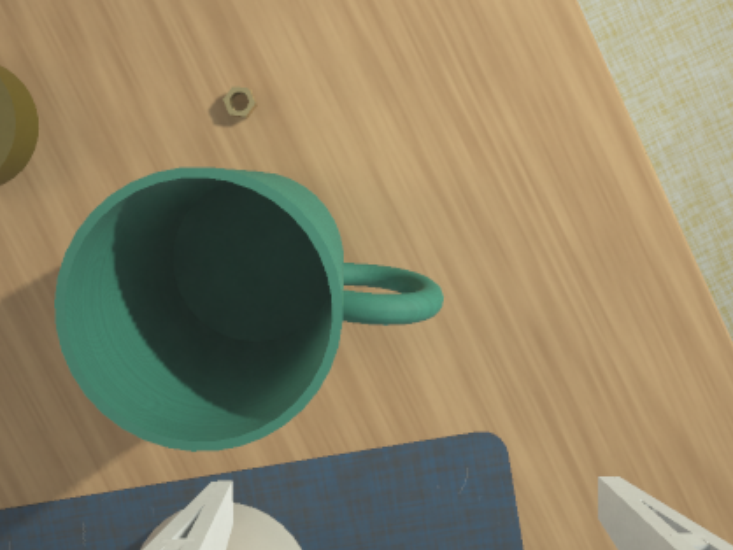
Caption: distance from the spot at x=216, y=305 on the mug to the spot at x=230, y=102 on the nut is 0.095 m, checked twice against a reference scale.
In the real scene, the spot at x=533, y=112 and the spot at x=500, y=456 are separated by 0.165 m, point to point.
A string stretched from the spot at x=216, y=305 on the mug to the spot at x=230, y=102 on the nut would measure 0.095 m.
